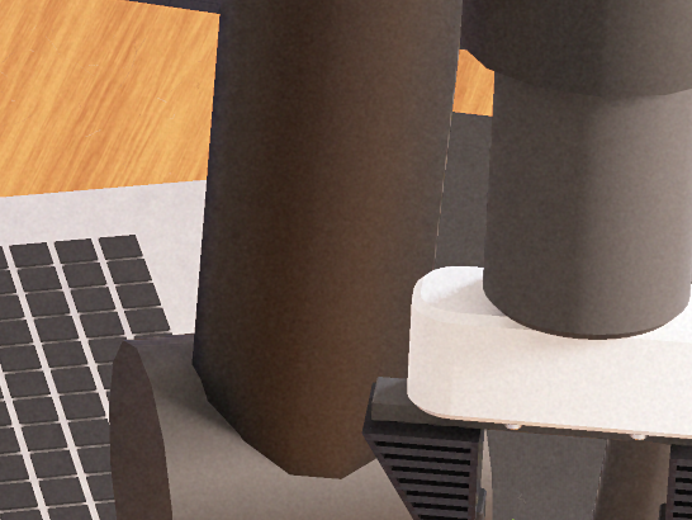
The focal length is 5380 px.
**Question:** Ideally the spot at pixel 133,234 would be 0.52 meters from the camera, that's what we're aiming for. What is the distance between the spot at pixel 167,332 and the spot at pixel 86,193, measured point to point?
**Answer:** 0.11 meters

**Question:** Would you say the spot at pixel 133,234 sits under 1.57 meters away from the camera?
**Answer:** no

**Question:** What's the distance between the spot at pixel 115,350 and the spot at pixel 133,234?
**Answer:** 0.09 meters

